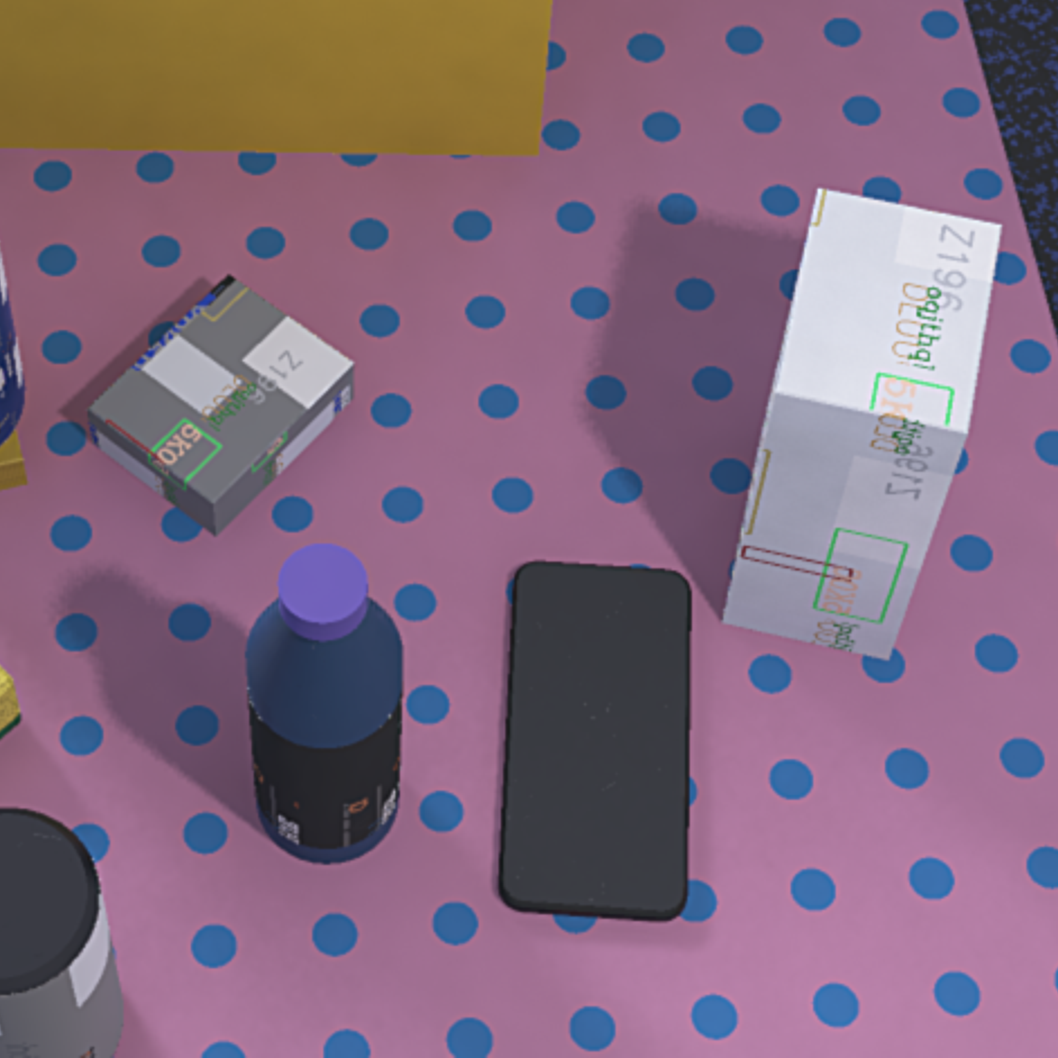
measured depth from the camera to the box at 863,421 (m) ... 0.983
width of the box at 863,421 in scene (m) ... 0.068
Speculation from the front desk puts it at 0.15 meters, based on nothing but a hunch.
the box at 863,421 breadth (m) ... 0.068
